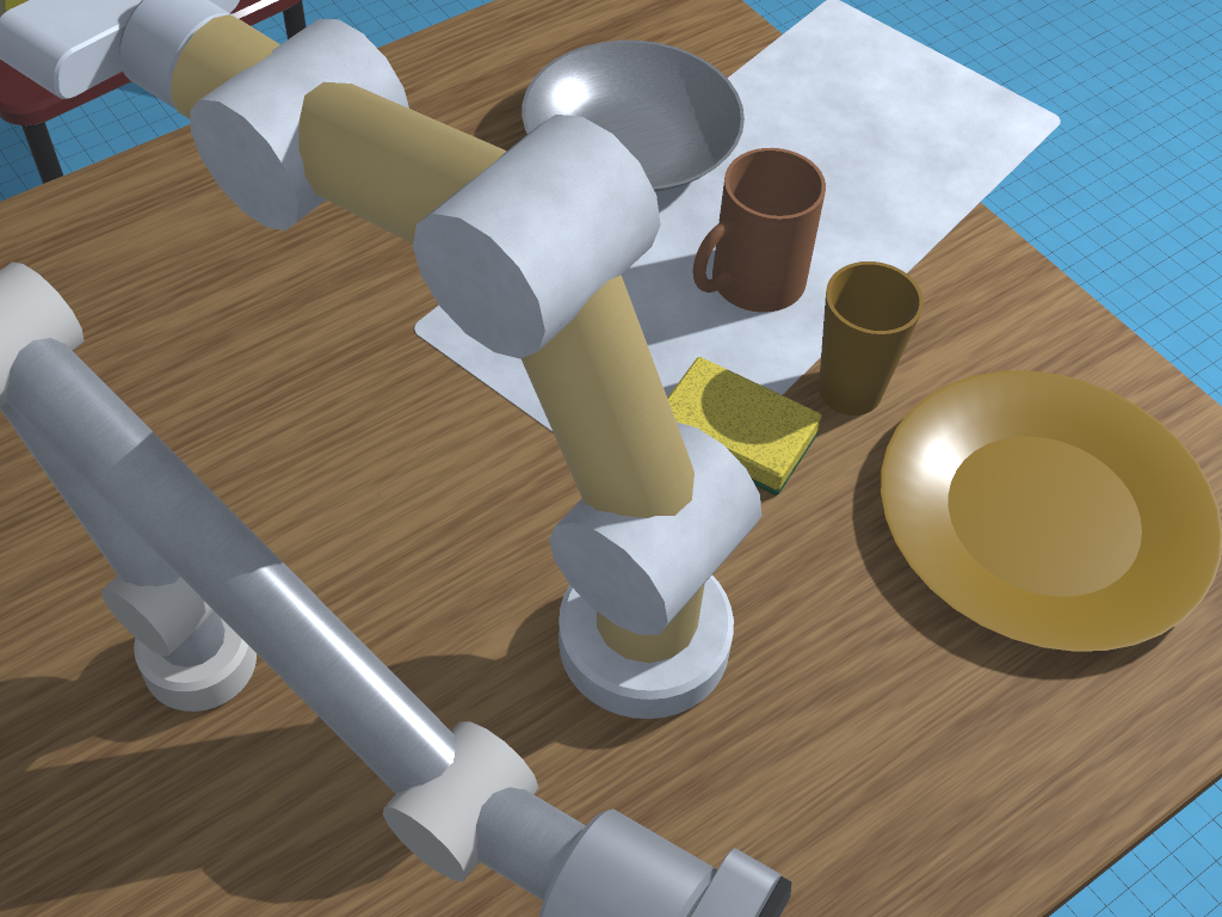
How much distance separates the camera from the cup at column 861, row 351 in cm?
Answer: about 104.2 cm
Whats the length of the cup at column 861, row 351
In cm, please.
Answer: about 11.2 cm
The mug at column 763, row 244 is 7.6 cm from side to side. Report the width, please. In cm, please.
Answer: 7.6 cm
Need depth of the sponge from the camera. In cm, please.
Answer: about 107.6 cm
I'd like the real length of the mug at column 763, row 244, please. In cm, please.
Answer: about 12.5 cm
